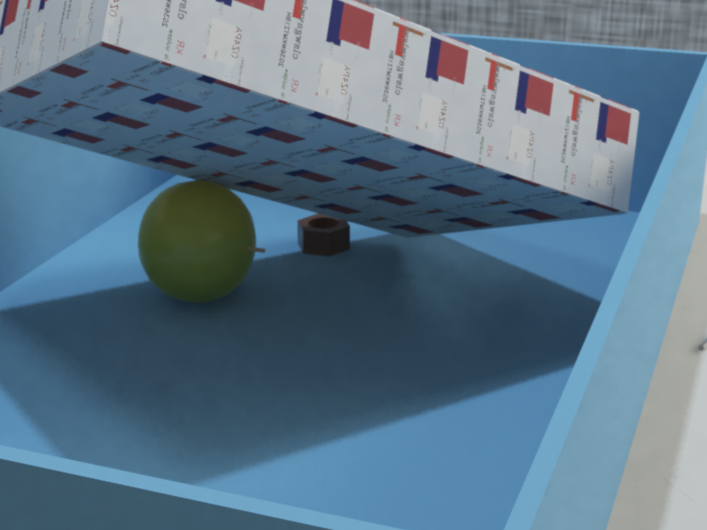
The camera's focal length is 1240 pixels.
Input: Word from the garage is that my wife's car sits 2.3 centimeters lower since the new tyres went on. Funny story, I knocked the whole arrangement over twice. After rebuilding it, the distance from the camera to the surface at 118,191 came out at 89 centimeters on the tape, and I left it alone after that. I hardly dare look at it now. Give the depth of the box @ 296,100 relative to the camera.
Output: About 55.8 centimeters
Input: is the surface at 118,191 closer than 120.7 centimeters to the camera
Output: Yes
